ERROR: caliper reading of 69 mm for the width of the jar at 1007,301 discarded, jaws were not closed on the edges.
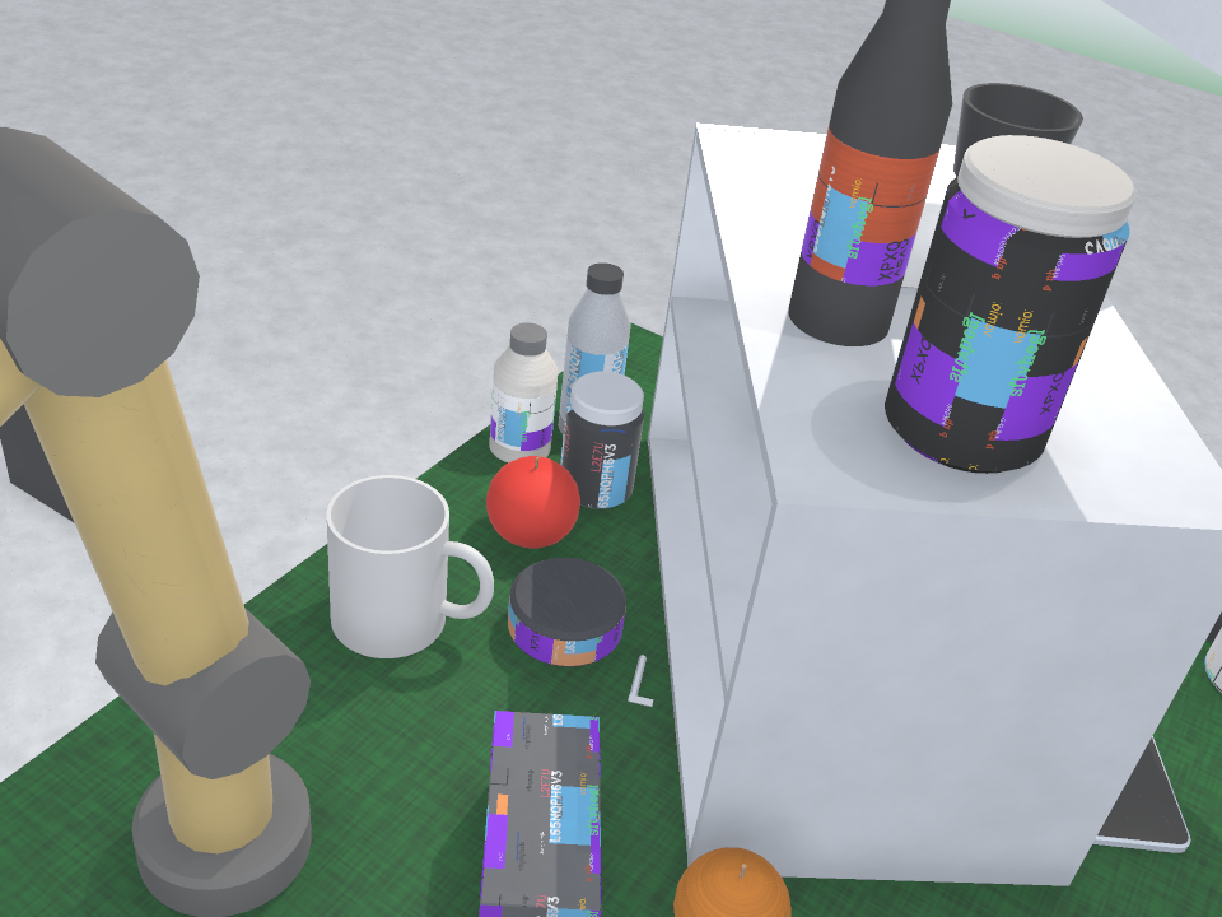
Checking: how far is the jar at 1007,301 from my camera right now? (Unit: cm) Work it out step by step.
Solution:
Real span ≈ 8.2 cm
Edge pixels: (923, 272), (1088, 336)
Span in the image = √((1088 − 923)² + (336 − 272)²) = 177 px
Focal length ≈ 1270 px
Depth = focal length × real span / span in the image = 1270 × 8.2 / 177 = 58.8 cm
